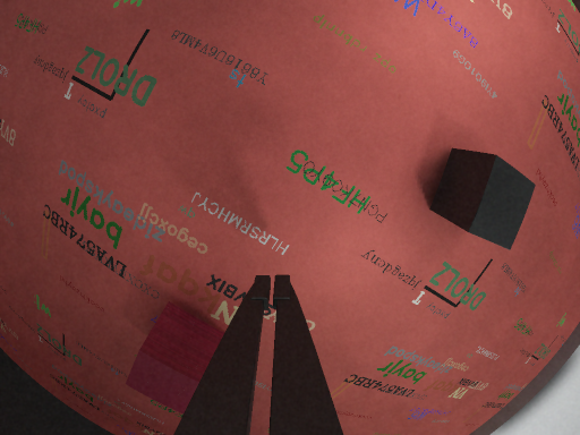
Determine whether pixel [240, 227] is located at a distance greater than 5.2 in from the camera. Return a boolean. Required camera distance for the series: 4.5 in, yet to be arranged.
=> True
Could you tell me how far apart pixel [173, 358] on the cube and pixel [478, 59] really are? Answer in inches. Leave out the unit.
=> 11.5
